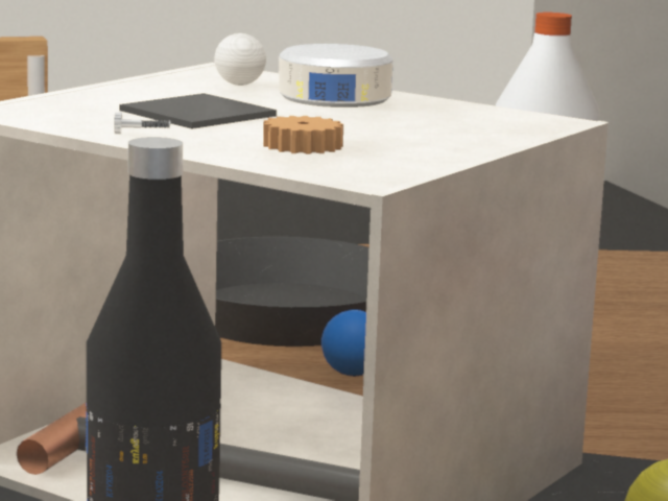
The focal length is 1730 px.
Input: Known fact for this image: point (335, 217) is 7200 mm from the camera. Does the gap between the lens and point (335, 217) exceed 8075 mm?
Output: No.
